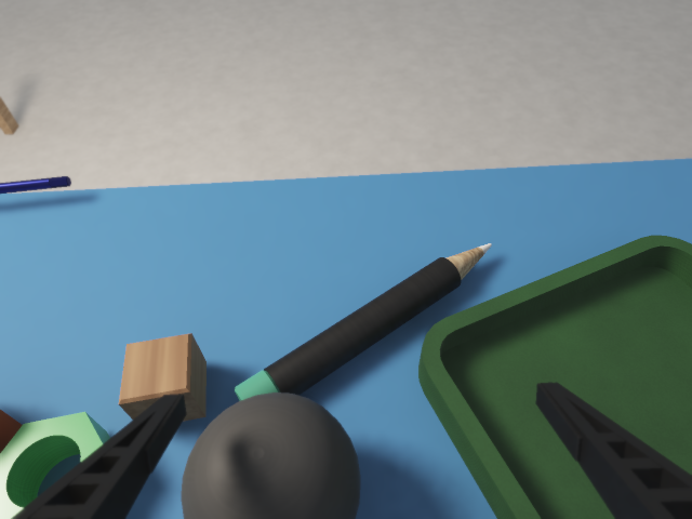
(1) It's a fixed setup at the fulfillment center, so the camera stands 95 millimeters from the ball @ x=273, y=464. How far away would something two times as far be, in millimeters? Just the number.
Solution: 190
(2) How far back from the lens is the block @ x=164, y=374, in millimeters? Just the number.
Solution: 132
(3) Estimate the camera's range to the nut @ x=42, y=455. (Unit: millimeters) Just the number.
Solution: 130
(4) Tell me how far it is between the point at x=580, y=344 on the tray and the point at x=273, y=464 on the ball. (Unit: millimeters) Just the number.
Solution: 108
